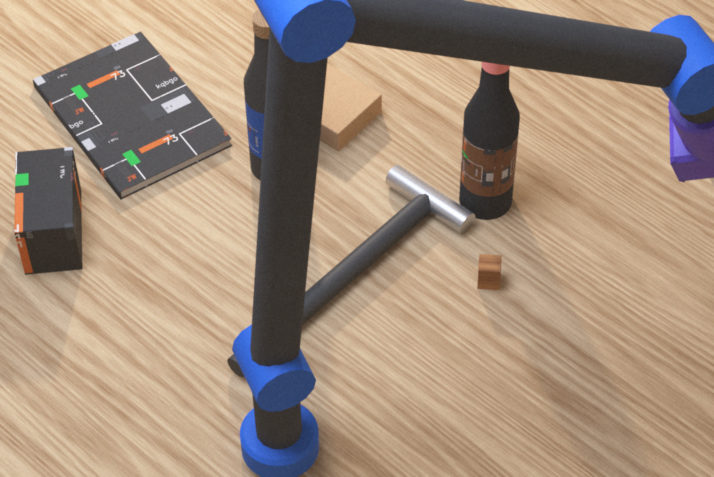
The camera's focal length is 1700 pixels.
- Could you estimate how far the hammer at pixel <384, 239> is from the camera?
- It's about 1.86 meters away.
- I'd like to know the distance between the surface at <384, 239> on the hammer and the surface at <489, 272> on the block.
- 0.12 meters or so.
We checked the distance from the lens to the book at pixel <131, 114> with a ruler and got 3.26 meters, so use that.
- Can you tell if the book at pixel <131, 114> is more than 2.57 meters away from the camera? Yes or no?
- Yes.
